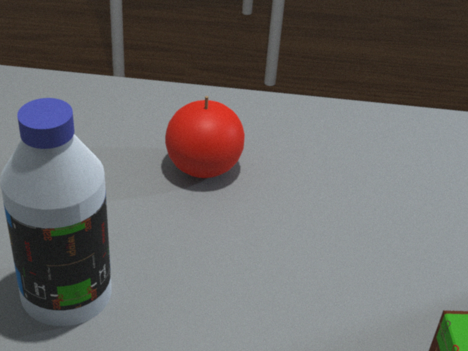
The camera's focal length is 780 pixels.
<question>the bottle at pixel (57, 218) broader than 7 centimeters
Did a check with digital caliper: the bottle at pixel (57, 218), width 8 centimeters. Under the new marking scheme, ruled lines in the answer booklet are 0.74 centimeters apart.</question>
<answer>Yes.</answer>
